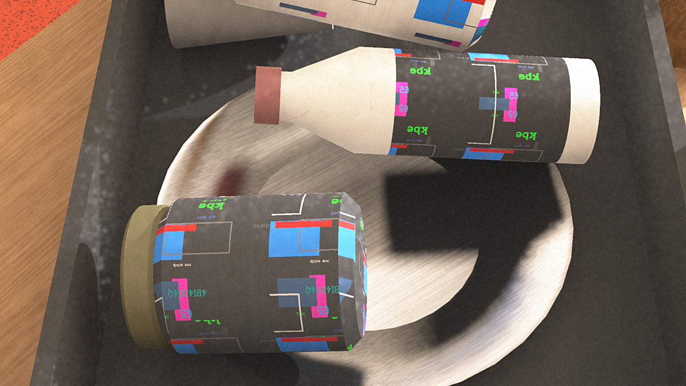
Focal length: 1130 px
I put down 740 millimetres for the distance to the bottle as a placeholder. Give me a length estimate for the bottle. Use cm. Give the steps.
Depth ~ 57.5 cm
Edges: (255, 94), (599, 112)
Size in pixels = sqrt((599 - 255)**2 + (112 - 94)**2) = 344 px
Real size = depth * size in pixels / focal length = 57.5 * 344 / 1130 = 17.5 cm
